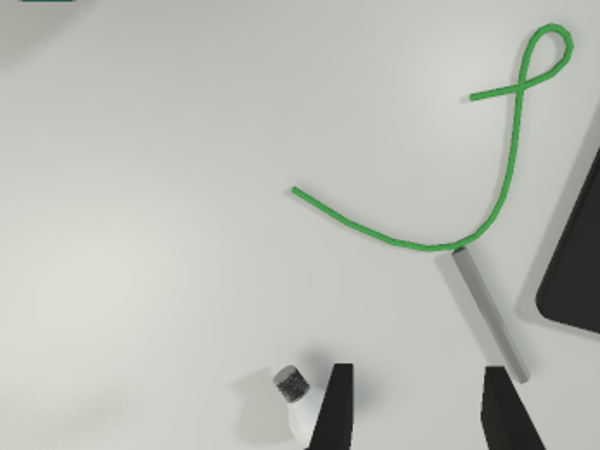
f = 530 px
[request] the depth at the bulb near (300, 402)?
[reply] roughly 263 mm
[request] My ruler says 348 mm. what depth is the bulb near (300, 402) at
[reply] 348 mm
